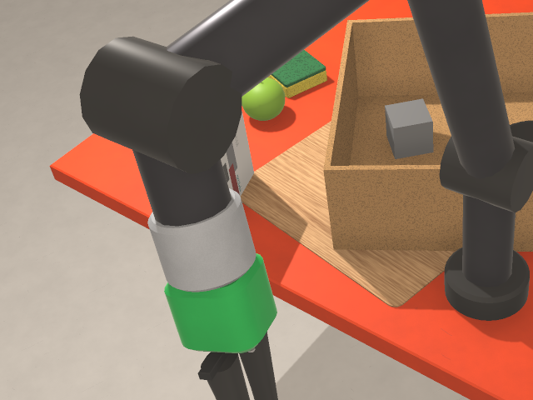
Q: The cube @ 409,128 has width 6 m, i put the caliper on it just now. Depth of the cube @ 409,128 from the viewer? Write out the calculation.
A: 6 m can't be right, so I'll go by the picture.
Physical size ≈ 6.0 cm
Endpoints: (387, 133), (432, 124)
Size in pixels = √((432 − 387)² + (133 − 124)²) = 46 px
Focal length ≈ 880 px
Distance = focal length × physical size ÷ size in pixels = 880 × 6.0 ÷ 46 = 114.8 cm
